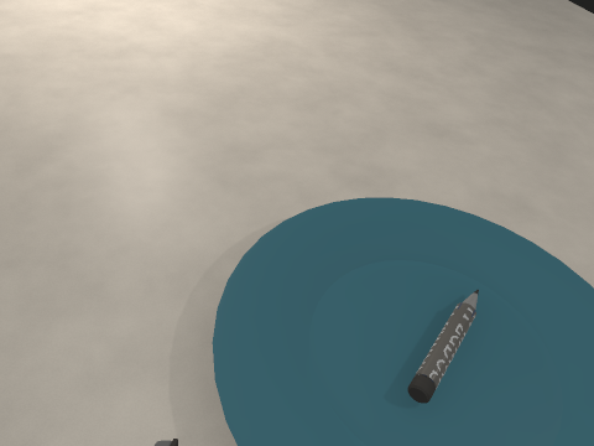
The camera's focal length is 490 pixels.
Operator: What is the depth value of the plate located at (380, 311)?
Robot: 29 cm
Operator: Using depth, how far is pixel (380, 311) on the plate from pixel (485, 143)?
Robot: 25 cm
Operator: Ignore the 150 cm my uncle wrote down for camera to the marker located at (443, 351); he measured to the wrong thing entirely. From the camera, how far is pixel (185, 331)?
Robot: 26.8 cm
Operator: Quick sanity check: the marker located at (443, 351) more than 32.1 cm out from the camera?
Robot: Nope
